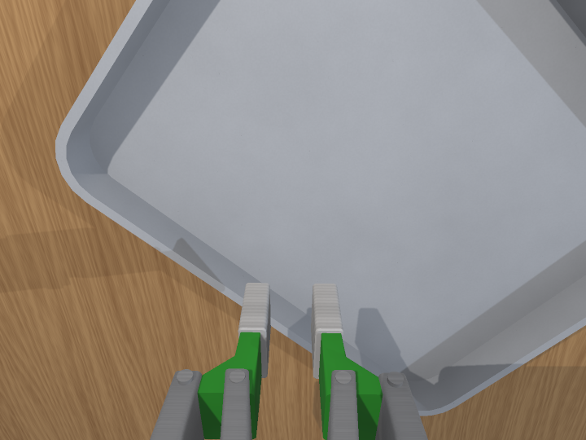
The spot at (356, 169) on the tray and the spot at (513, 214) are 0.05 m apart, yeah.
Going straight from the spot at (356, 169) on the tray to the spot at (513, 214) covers 0.05 m.
